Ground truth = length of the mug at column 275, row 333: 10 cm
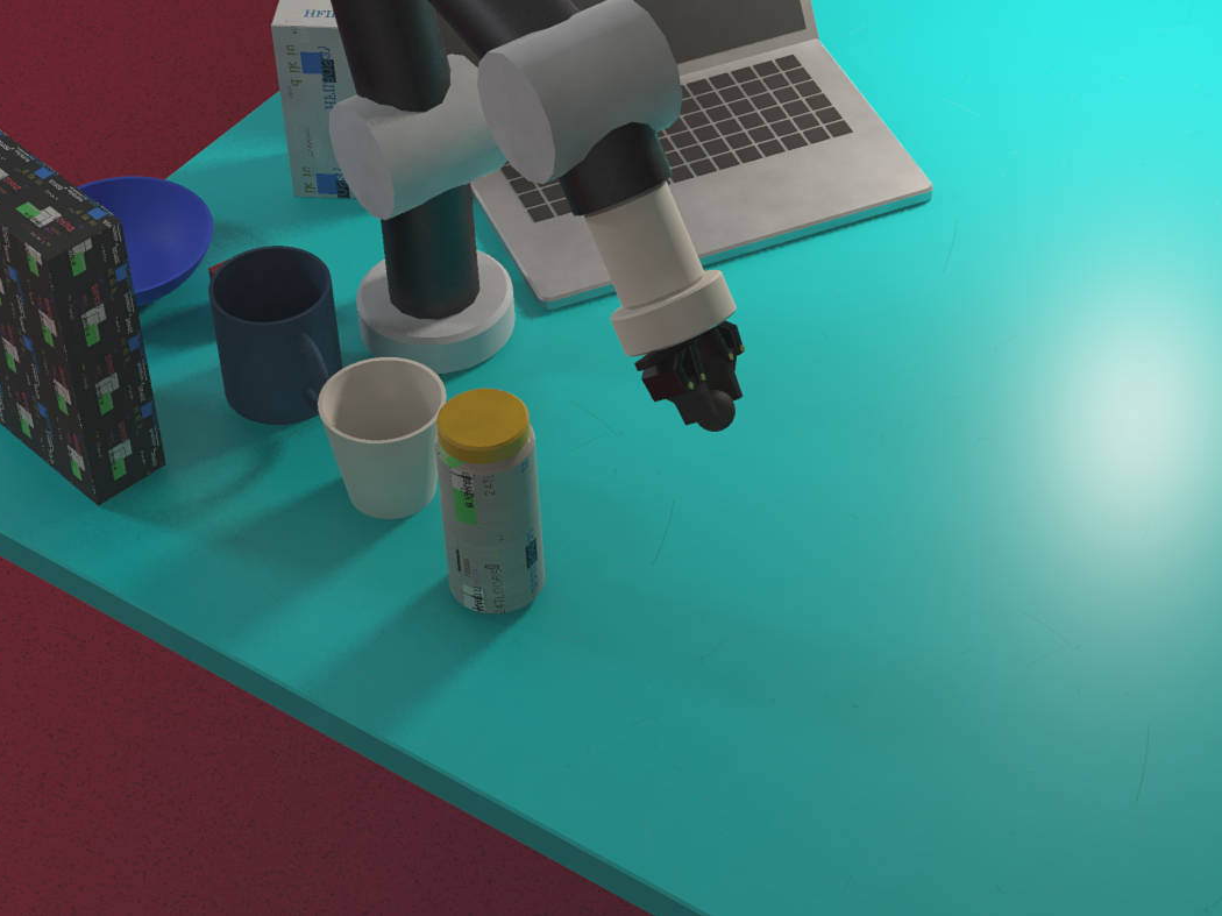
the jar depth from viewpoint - 160 cm
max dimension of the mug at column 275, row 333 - 10 cm
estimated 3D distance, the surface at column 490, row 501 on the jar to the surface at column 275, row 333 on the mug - 20 cm
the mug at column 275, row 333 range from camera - 173 cm
